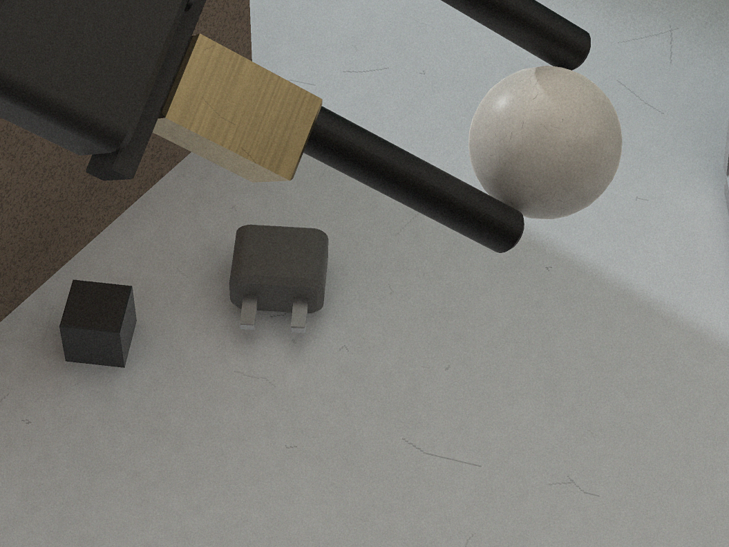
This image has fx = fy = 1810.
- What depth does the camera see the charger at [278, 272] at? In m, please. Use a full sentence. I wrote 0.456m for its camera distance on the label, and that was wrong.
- The charger at [278, 272] has a depth from the camera of 0.787m.
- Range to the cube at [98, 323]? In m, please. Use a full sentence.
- Along the camera's viewing axis, the cube at [98, 323] is 0.764m out.
